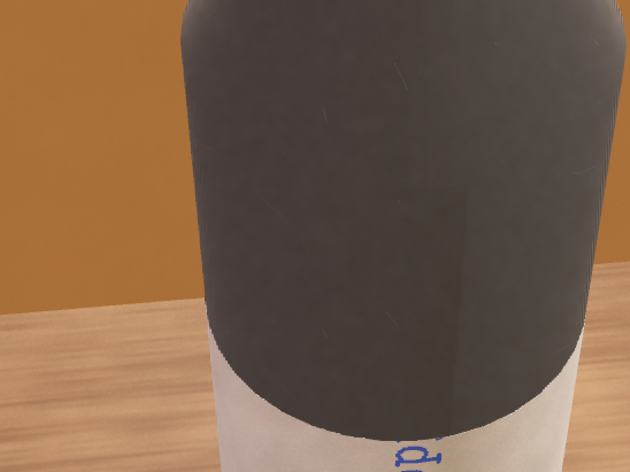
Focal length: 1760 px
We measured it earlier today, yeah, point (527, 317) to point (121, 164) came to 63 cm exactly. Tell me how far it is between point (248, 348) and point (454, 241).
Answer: 6.4 cm
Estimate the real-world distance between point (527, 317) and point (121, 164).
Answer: 63 cm
